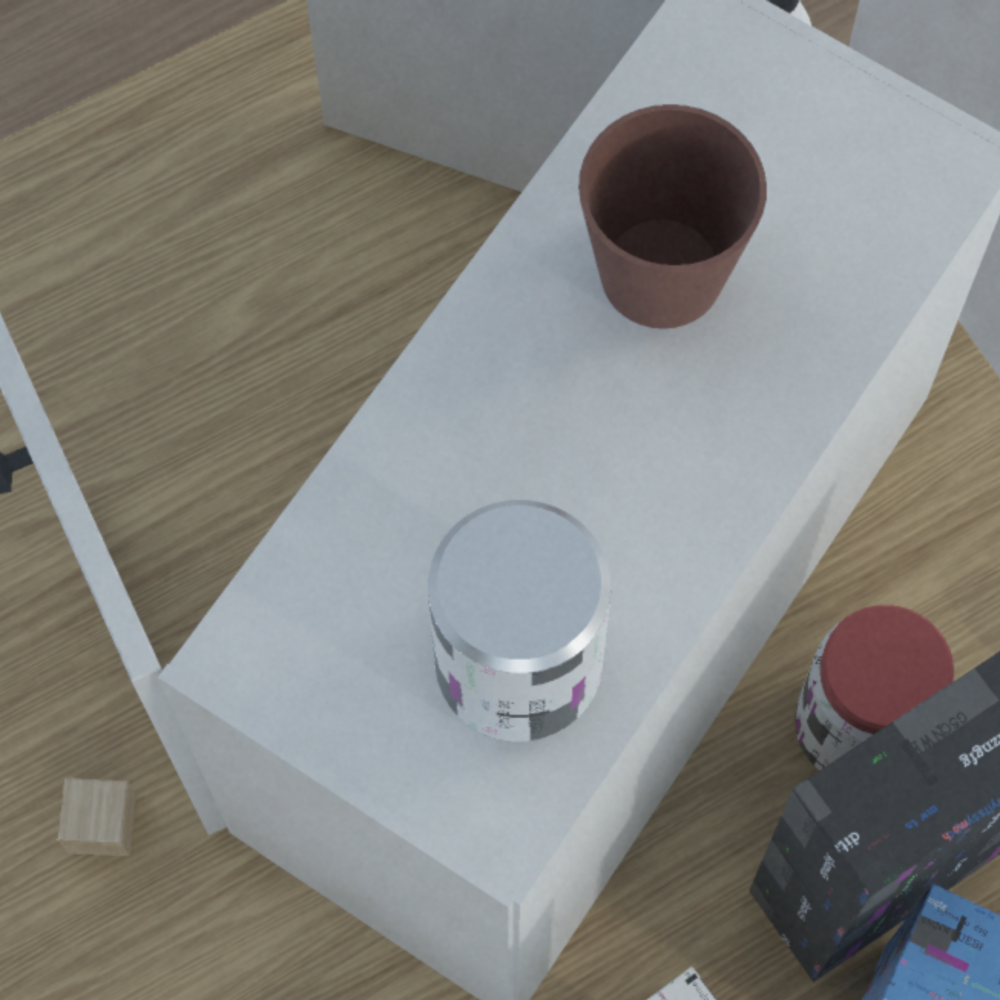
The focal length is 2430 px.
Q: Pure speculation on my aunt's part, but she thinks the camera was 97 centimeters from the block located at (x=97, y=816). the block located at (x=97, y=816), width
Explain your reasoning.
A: Depth ~ 131.8 cm
Endpoints: (61, 815), (133, 818)
Span in the image = sqrt((133 - 61)**2 + (818 - 815)**2) = 72 px
Physical span = depth * span in the image / focal length = 131.8 * 72 / 2430 = 3.9 cm
